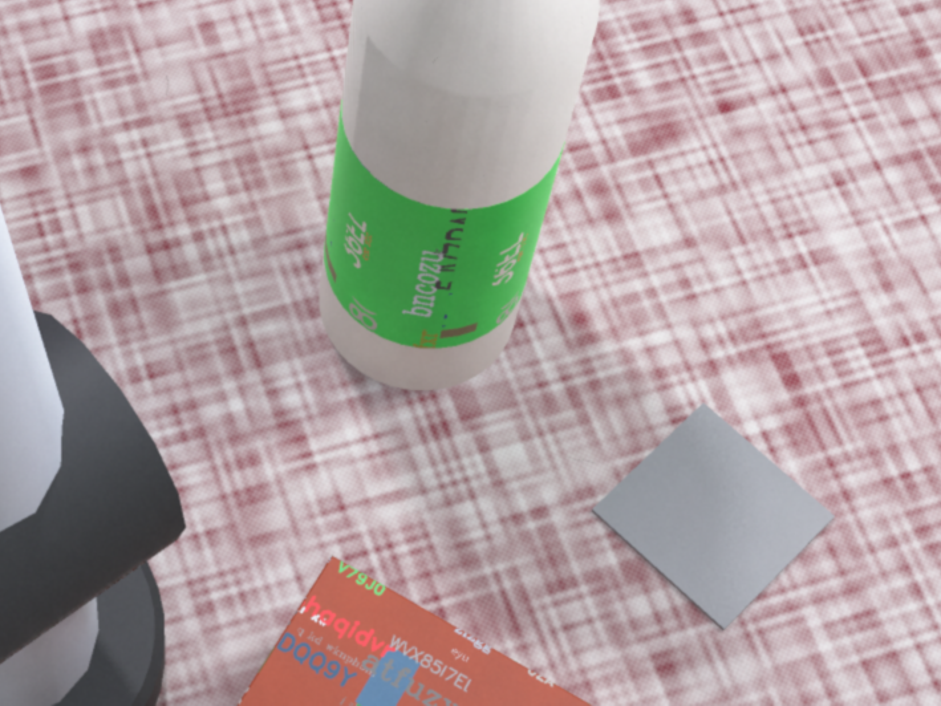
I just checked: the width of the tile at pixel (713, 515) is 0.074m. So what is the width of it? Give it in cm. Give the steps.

Actual span ≈ 7.4 cm, as given
So the width is 7.4 cm.
